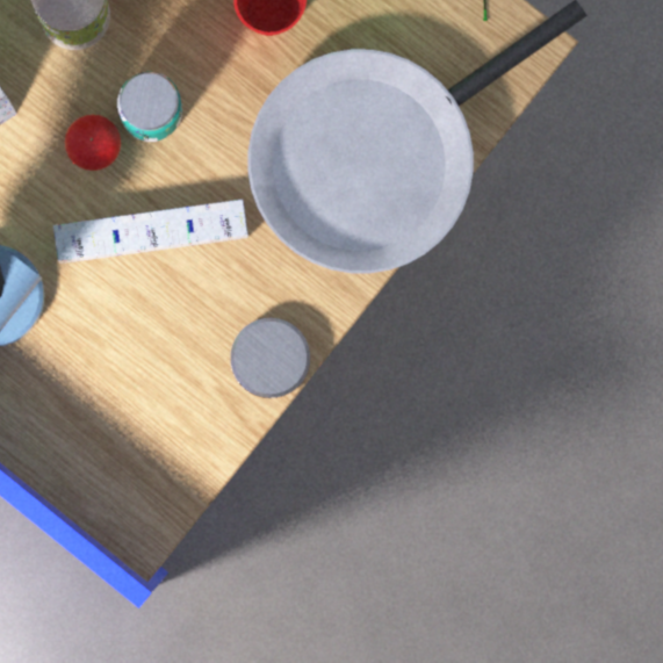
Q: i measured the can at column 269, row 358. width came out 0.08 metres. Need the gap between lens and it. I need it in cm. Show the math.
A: True size = 8.0 cm, as given
Edge pixels: (230, 358), (309, 358)
Size in the image = 309 − 230 = 79 px
Focal length ≈ 3320 px
Distance from the camera = focal length × true size / size in the image = 3320 × 8.0 / 79 = 336.2 cm
